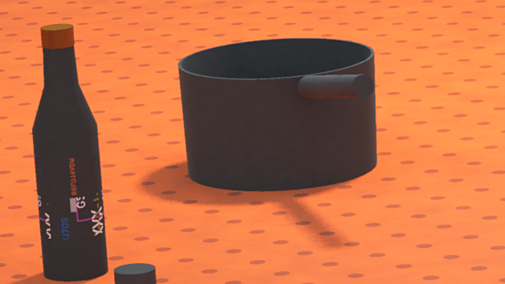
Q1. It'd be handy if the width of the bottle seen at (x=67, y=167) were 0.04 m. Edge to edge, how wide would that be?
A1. ~0.06 m.

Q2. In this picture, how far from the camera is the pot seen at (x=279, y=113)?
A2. ~3.23 m.

